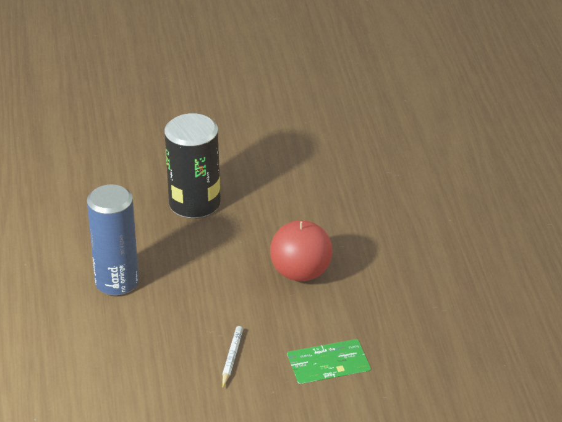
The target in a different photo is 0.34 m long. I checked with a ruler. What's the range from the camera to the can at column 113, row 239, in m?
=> 1.97 m
